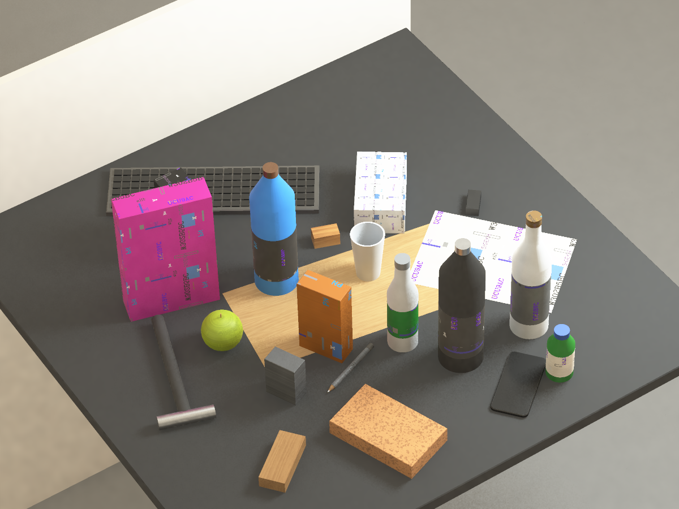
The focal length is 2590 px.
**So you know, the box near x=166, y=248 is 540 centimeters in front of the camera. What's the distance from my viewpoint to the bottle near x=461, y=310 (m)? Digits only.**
5.26

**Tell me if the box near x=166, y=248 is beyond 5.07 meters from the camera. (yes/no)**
Yes

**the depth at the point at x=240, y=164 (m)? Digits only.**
5.85

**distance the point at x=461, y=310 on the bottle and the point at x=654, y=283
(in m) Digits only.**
0.53

